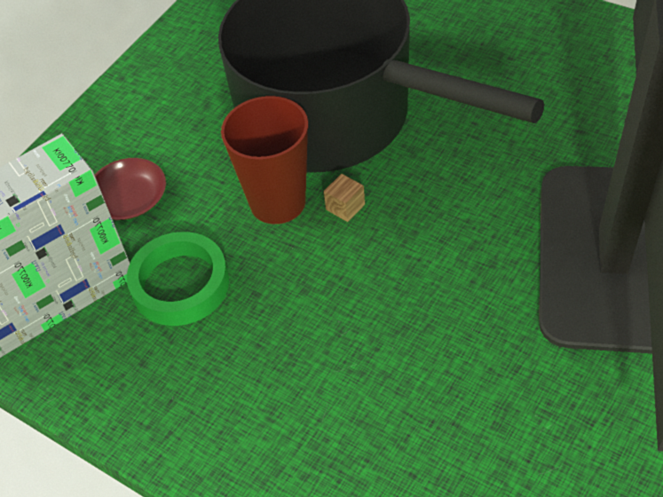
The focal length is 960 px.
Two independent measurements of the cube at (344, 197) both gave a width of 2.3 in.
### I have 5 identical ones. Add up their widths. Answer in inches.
11.5

